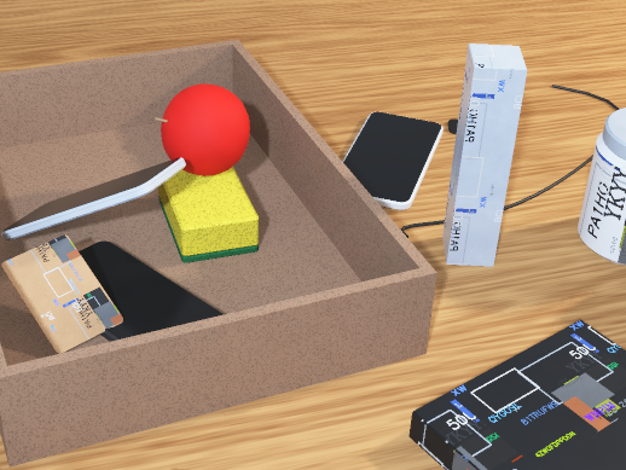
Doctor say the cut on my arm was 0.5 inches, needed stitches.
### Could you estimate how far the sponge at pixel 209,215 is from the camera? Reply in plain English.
The z-distance from the camera to the sponge at pixel 209,215 is 33.6 inches.

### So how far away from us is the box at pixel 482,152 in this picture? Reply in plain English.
The camera is separated from the box at pixel 482,152 by 32 inches.

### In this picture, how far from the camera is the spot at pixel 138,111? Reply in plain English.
The camera is separated from the spot at pixel 138,111 by 40.4 inches.

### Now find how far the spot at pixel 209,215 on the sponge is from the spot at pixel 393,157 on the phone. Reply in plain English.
The spot at pixel 393,157 on the phone and the spot at pixel 209,215 on the sponge are 8.7 inches apart.

